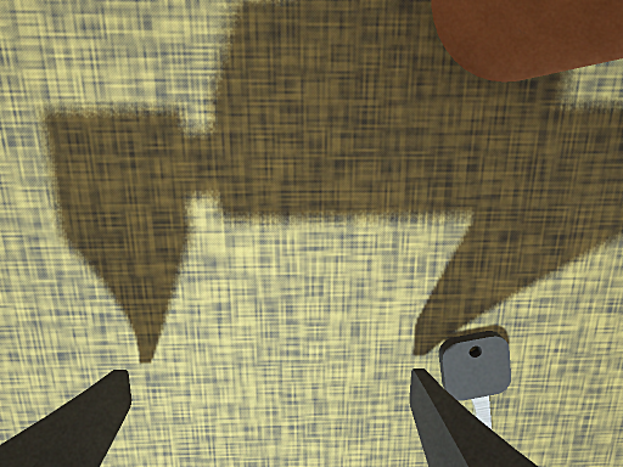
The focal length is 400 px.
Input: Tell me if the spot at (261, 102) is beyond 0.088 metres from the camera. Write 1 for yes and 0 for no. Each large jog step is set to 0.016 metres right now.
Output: 1
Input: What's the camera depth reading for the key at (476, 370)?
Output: 0.124 metres
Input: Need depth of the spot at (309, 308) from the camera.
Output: 0.121 metres
